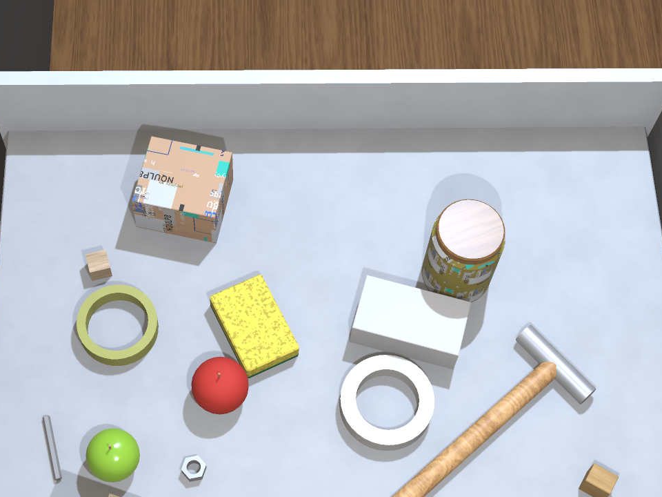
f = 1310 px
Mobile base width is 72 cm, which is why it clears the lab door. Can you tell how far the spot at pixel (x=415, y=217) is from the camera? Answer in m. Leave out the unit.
1.7

